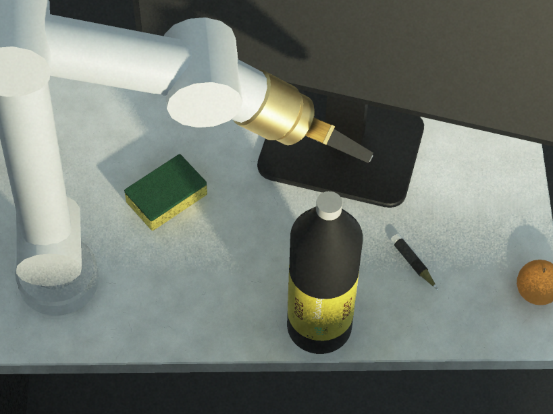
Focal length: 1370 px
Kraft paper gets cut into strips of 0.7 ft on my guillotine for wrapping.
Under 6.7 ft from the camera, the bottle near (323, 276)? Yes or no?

yes

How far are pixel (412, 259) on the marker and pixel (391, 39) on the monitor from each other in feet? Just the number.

1

